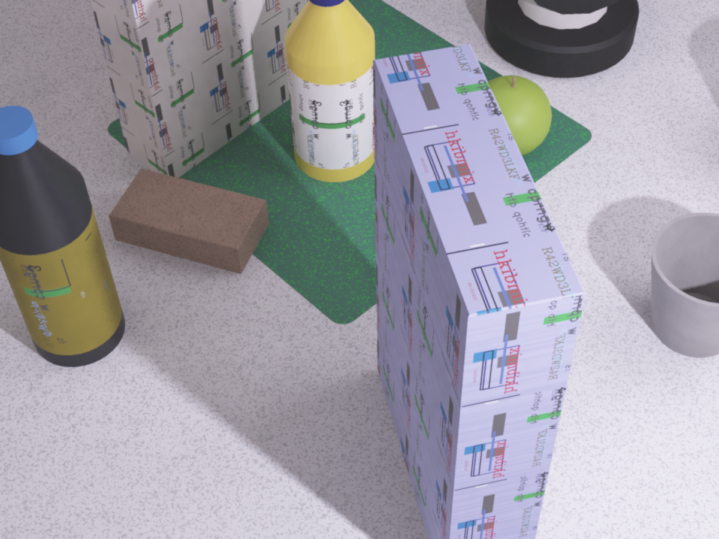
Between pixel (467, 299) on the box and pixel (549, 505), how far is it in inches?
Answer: 11.7
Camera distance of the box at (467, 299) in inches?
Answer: 19.8
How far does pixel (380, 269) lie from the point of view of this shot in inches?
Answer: 28.3
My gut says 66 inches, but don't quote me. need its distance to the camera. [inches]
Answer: 28.3
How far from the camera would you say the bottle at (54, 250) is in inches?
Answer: 29.1
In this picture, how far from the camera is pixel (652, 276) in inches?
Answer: 31.5
